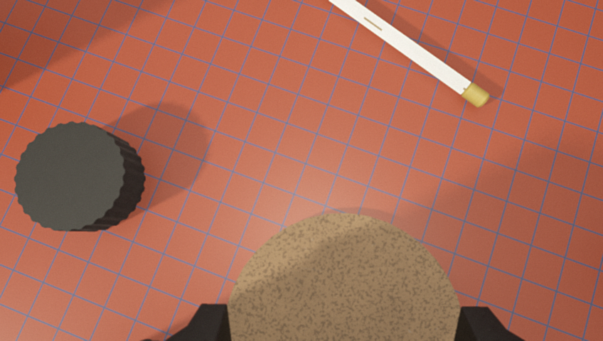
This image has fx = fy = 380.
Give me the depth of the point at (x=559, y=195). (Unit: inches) roughly 6.7 inches
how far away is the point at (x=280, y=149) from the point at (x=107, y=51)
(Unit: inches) roughly 3.9 inches
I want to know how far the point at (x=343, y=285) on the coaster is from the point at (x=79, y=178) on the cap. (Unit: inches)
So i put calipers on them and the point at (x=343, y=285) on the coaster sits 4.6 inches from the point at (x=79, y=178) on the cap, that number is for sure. 4.6 inches
